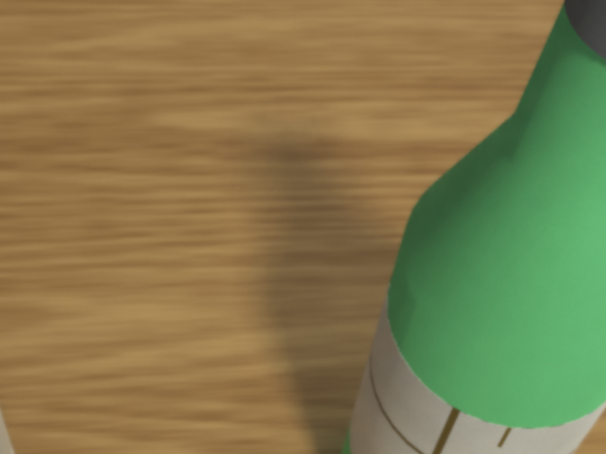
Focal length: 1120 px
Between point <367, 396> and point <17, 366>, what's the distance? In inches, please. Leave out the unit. 5.5
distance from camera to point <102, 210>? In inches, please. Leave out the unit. 16.4
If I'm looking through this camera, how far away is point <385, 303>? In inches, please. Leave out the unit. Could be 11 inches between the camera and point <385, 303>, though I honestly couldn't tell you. 10.7
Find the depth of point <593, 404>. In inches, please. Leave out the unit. 9.9
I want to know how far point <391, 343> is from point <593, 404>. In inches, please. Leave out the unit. 1.9
